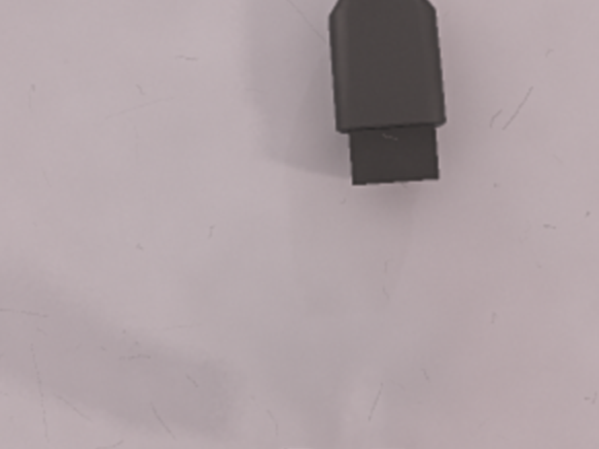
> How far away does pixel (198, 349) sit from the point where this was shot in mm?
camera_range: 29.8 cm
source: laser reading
298 mm
